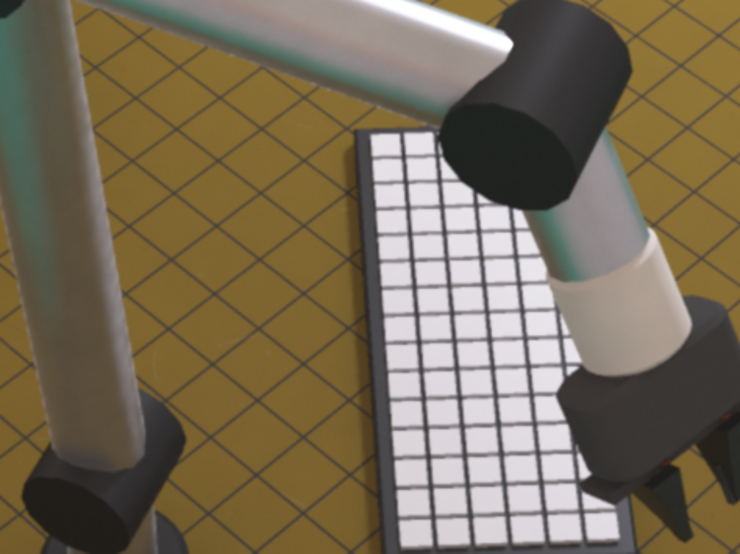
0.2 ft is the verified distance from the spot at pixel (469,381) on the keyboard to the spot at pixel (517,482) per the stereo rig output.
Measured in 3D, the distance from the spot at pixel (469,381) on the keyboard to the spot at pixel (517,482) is 0.2 ft.
